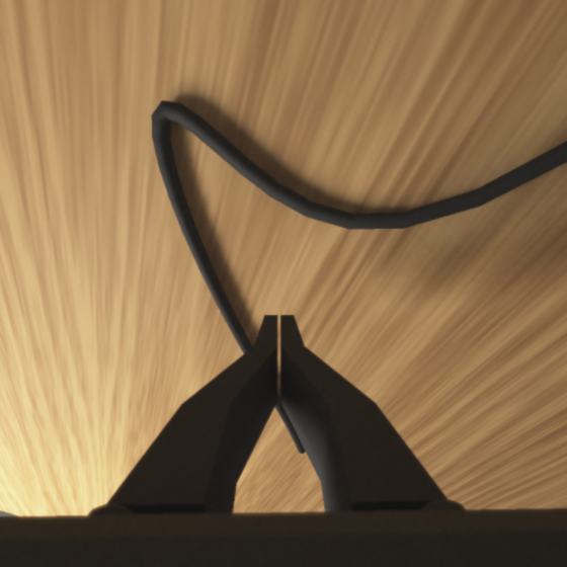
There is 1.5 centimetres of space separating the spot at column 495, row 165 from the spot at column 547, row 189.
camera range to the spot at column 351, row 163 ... 6.5 centimetres.
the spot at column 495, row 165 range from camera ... 6.1 centimetres.
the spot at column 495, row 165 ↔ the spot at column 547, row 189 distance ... 1.5 centimetres.
